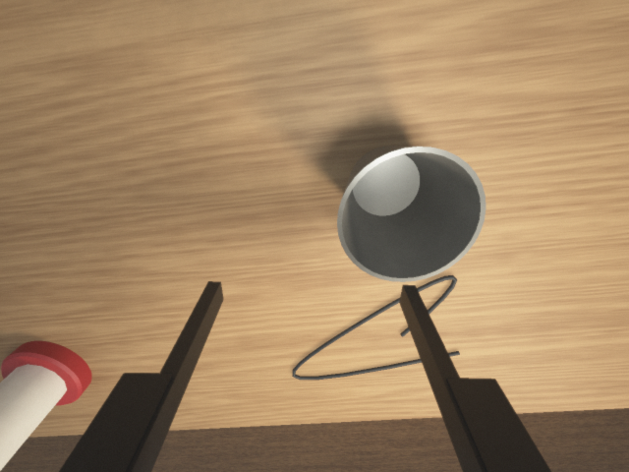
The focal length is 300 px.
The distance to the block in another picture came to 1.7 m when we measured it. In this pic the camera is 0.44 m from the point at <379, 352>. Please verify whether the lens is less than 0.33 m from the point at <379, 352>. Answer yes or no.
no
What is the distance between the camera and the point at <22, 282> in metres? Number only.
0.401
